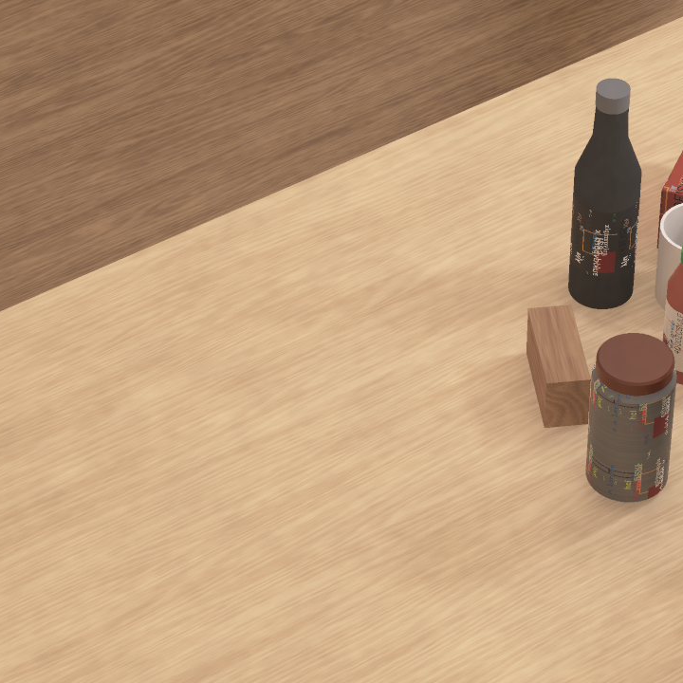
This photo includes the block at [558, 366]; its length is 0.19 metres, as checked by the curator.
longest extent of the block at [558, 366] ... 0.19 metres
